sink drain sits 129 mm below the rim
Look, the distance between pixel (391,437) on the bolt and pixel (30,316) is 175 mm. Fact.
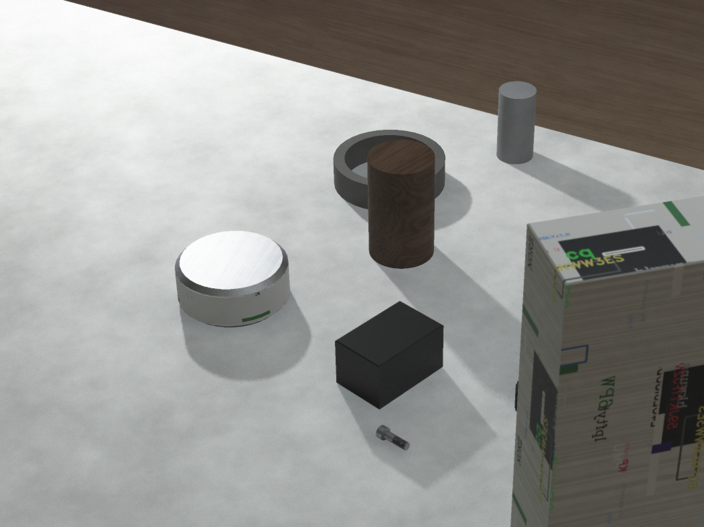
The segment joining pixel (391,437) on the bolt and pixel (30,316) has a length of 175 mm.
